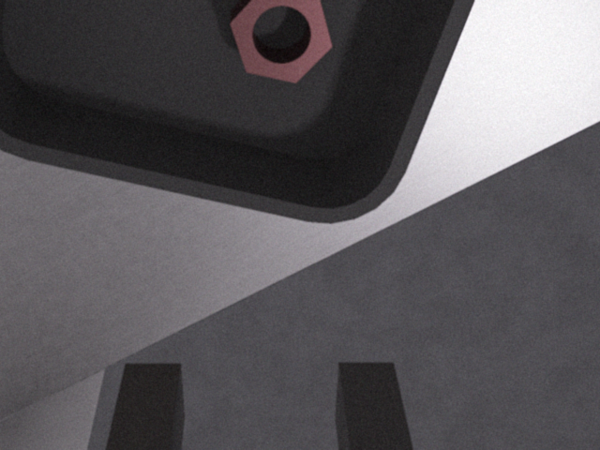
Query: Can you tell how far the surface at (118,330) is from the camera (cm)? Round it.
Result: 43 cm
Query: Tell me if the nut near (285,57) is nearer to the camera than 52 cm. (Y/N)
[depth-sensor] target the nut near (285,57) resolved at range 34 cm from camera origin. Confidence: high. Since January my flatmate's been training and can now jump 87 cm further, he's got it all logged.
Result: Y
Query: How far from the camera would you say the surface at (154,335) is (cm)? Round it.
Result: 44 cm
